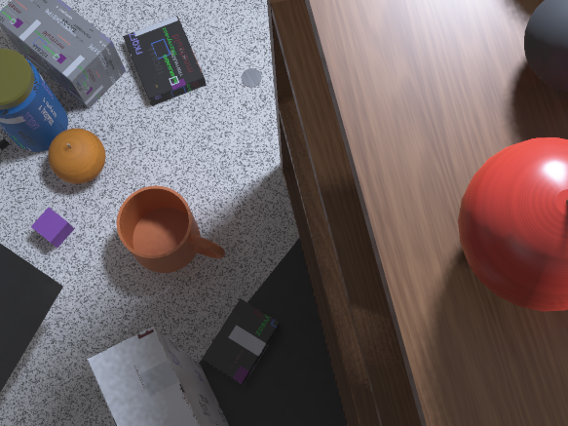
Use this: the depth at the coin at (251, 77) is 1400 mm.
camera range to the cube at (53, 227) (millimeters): 1303
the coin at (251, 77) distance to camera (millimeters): 1400
